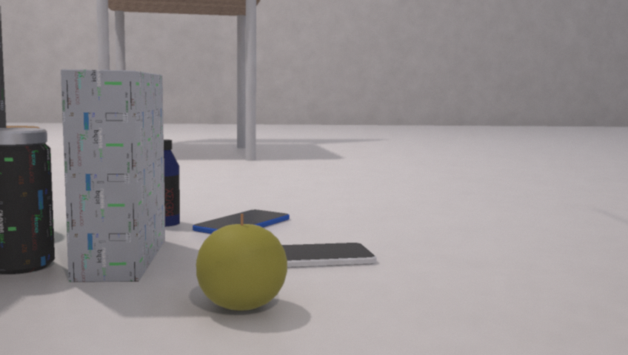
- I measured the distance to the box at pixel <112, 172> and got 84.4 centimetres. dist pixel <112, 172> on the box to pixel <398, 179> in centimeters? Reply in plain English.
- Between pixel <112, 172> on the box and pixel <398, 179>, the distance is 120.2 centimeters.
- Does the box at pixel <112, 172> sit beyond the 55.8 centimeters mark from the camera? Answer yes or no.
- yes
